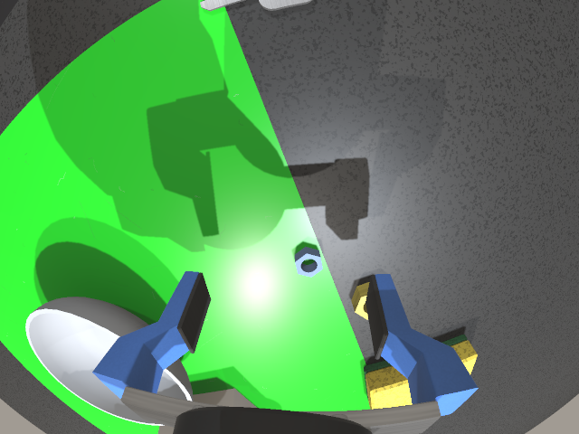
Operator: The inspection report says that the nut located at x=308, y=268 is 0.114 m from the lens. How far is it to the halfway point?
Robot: It works out to 0.057 m.
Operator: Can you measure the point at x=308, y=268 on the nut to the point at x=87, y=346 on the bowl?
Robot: Straight line: 0.144 m.
